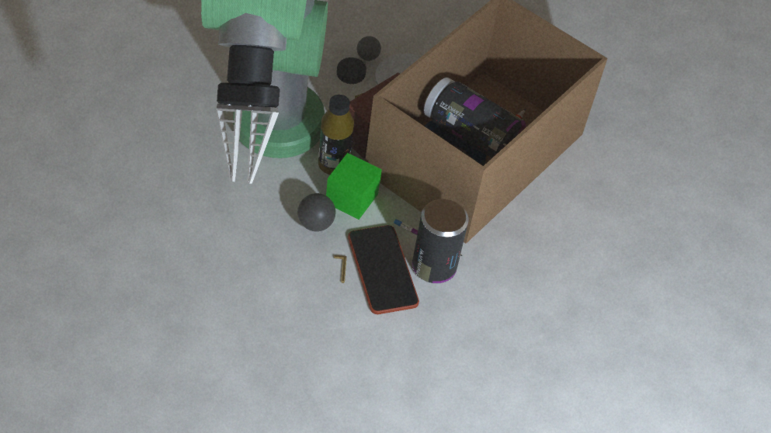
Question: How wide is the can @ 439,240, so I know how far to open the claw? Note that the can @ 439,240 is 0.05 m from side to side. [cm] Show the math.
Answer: True span = 5.0 cm, as given
Answer: 5.0 cm
